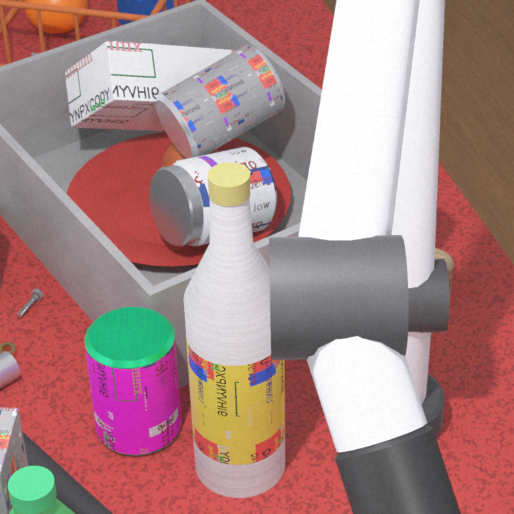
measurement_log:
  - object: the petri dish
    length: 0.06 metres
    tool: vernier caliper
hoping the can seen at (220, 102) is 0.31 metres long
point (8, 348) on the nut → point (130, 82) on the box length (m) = 0.29
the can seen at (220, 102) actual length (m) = 0.12
